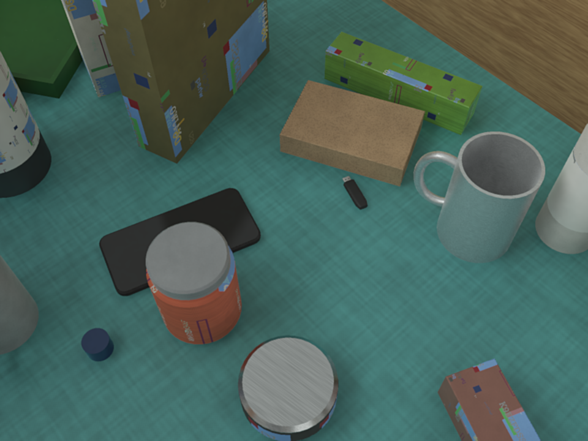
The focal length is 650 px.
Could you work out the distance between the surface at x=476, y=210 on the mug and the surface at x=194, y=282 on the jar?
roughly 257 mm
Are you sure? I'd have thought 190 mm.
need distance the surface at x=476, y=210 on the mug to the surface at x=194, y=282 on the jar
Close to 257 mm.
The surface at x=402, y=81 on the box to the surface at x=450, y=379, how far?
Just about 342 mm.
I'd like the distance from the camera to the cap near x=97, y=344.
It's about 587 mm away.
